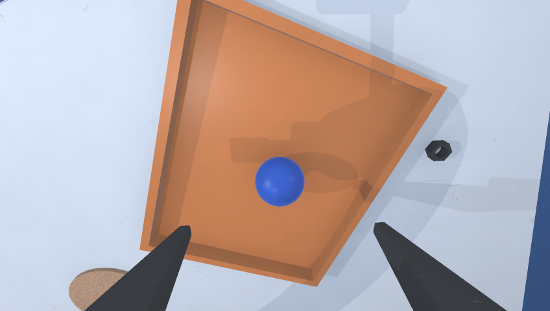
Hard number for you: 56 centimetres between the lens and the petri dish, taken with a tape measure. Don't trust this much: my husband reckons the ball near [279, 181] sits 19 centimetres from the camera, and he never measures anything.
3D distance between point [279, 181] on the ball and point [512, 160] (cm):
22
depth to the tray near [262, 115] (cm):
18
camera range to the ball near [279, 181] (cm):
16
